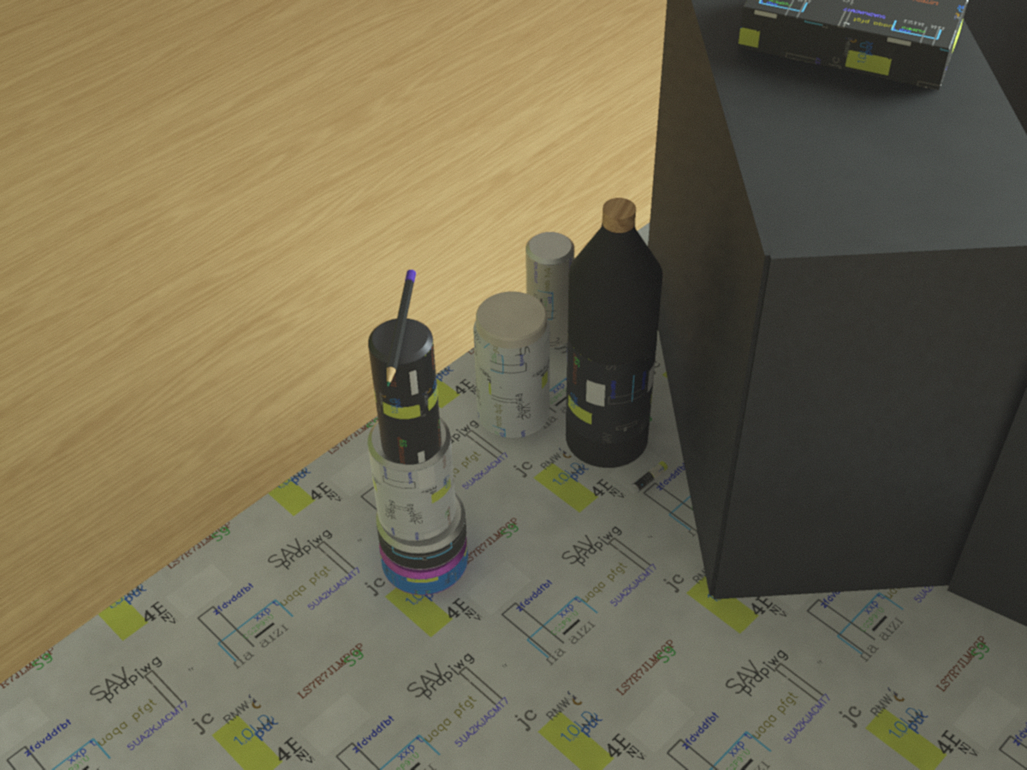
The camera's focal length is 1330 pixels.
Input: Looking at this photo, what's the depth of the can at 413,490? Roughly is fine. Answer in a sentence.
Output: It's about 118 centimeters away.
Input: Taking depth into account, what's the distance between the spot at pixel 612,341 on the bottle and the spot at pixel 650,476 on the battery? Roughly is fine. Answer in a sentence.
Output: The distance is about 18 centimeters.
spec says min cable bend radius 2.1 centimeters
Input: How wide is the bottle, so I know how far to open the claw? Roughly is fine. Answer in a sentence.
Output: That'd be about 9 centimeters.
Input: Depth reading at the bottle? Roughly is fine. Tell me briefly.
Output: Estimated at 125 centimeters.
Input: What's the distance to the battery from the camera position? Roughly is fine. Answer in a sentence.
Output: It's about 136 centimeters away.
